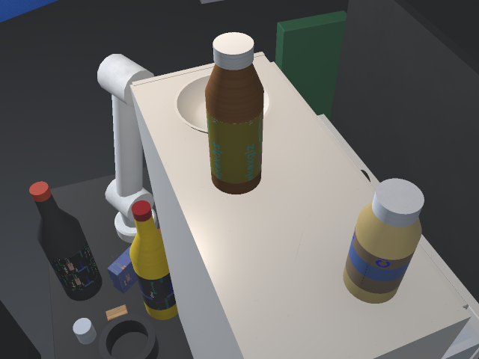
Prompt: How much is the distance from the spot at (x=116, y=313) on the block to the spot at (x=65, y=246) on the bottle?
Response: 7 inches

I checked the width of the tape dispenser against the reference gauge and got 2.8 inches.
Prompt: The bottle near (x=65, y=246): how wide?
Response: 3 inches

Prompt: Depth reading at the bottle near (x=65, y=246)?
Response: 34 inches

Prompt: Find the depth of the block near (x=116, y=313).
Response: 37 inches

